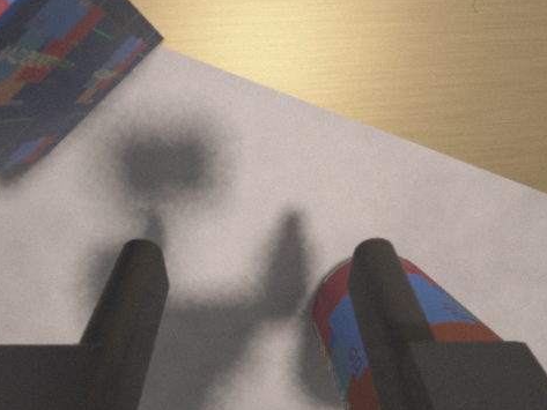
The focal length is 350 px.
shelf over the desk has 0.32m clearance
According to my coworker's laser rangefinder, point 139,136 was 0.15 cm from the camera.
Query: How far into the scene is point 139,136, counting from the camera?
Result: 0.15 cm can't be right. It looks like about 0.152m.
